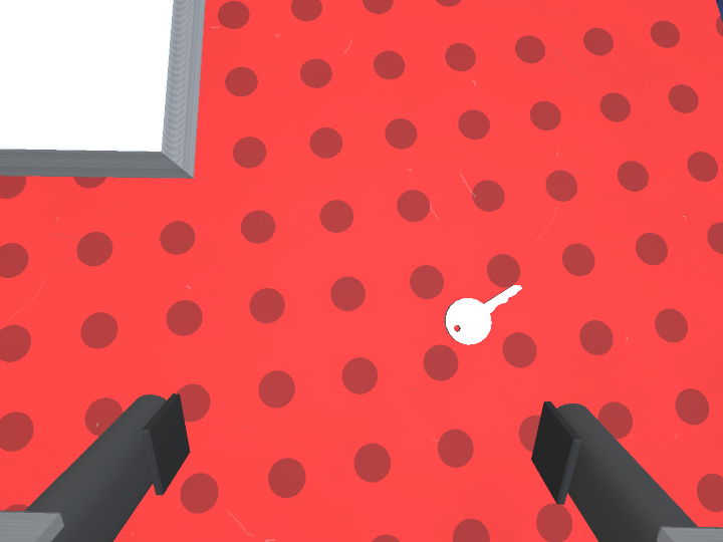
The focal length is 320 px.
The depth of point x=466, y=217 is 19.2 centimeters.
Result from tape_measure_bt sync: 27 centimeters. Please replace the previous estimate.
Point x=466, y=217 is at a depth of 27 centimeters.
